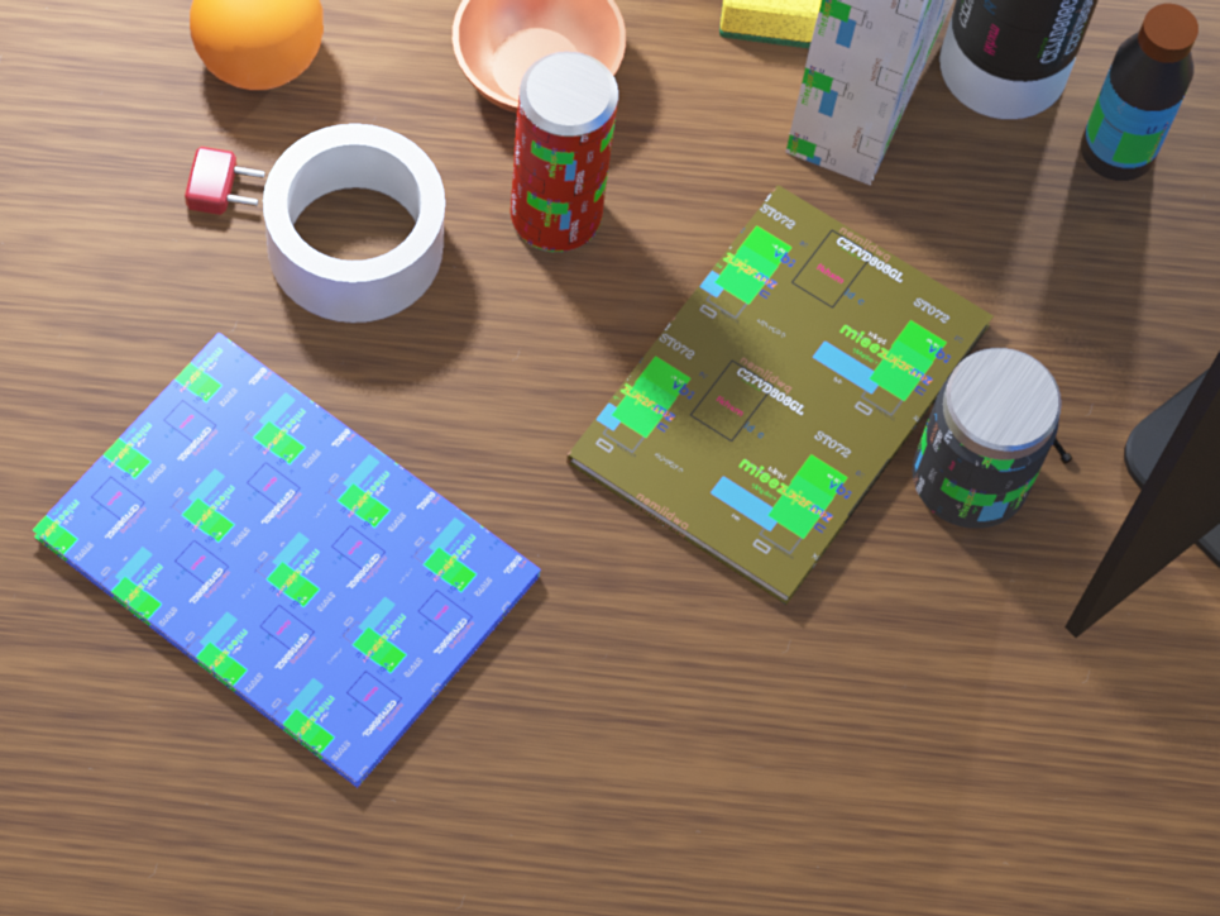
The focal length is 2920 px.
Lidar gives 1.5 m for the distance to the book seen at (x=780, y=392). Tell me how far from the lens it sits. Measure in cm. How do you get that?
Distance from the camera ≈ 150.0 cm (as stated)
So the depth is 150.0 cm.
